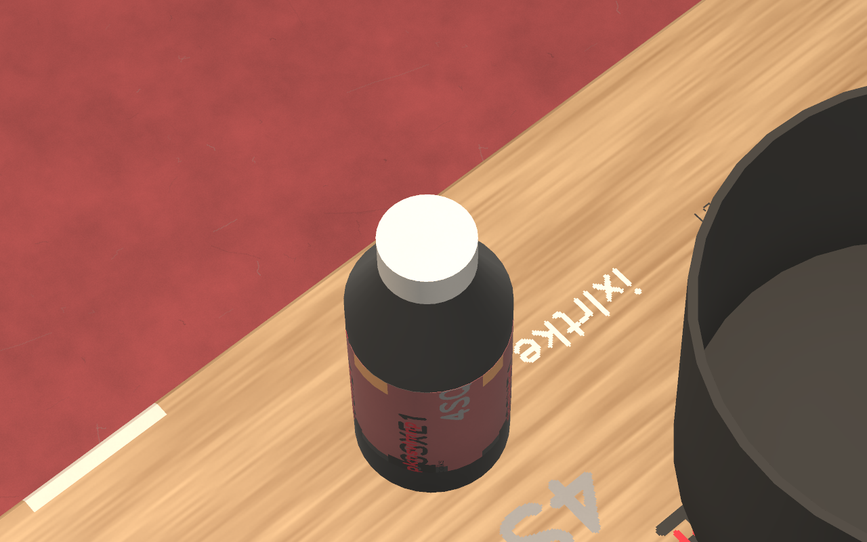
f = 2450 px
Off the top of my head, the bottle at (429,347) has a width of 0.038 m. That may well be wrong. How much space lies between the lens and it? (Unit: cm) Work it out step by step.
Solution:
True size ≈ 5.1 cm
Opposite edges: (347, 343), (512, 343)
Size in the image = 512 - 347 = 165 px
Distance = focal length * true size / size in the image = 2450 * 5.1 / 165 = 75.7 cm
